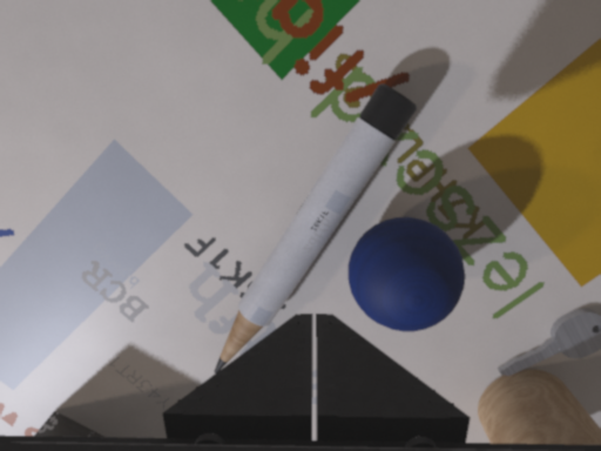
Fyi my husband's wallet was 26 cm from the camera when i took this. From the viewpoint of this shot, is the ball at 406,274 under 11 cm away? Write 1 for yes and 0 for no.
0
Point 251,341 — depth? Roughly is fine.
Roughly 20 cm
